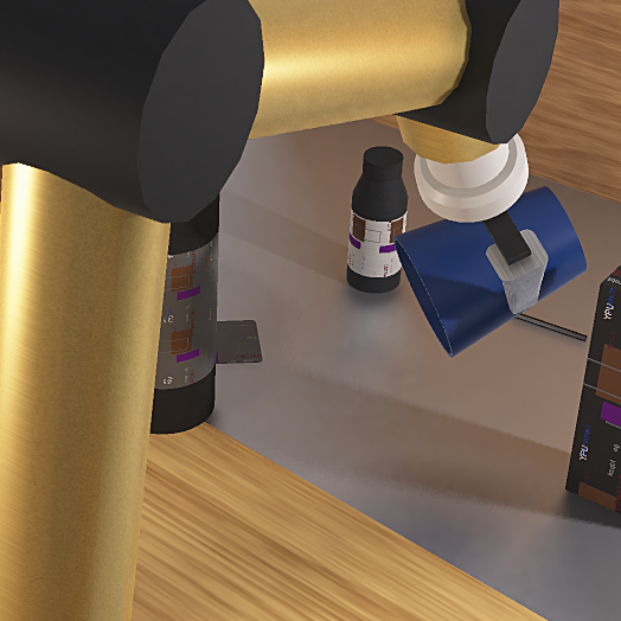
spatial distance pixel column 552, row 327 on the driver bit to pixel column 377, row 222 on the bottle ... 0.5ft
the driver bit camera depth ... 4.7ft
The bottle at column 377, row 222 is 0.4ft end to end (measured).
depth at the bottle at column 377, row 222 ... 4.9ft
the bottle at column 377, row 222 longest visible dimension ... 0.4ft
